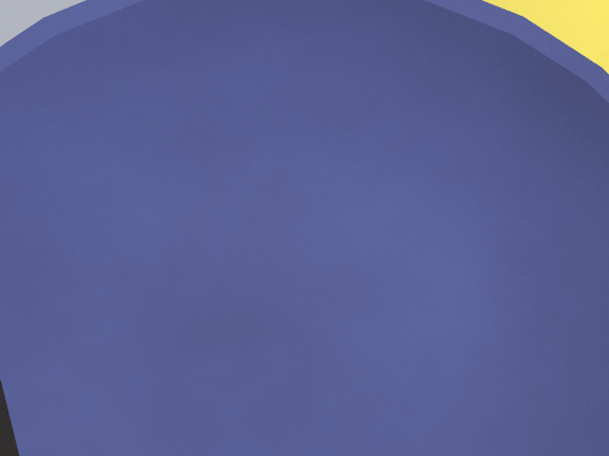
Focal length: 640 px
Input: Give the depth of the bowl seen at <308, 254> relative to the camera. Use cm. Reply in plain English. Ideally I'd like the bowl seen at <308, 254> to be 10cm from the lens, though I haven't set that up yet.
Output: The camera sees the bowl seen at <308, 254> at a depth of 14.6cm.
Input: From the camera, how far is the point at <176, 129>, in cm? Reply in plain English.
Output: The range from the camera to the point at <176, 129> is 12.9cm.
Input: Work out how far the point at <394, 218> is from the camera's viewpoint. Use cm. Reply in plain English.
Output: Measured from the camera, the point at <394, 218> is 14.3cm away.
